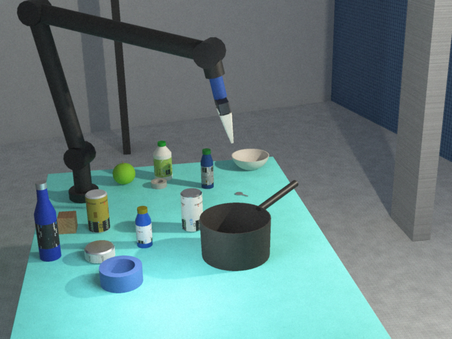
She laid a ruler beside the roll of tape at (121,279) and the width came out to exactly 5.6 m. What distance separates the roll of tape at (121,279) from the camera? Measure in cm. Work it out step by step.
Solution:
5.6 m can't be right, so I'll go by the picture.
Real span: about 10.9 cm
Edges: (100, 276), (142, 272)
Span in the image = sqrt((142 - 100)^2 + (276 - 272)^2) = 42 px
Focal length: about 670 px
Depth = focal length * real span / span in the image = 670 * 10.9 / 42 = 173.9 cm
